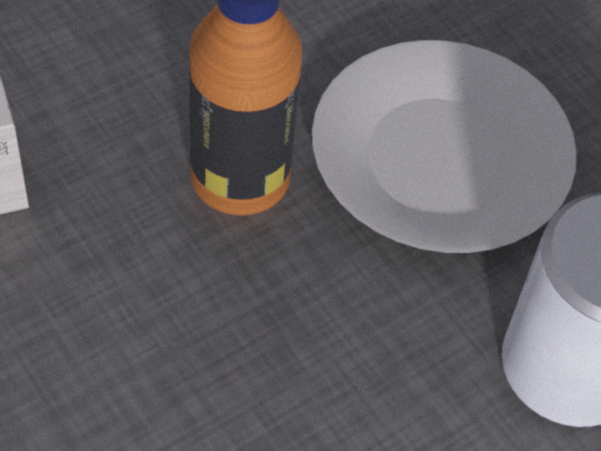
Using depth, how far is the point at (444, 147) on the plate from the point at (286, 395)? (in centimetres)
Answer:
18.3 cm.
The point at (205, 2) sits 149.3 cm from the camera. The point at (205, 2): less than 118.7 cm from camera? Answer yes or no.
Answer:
No.
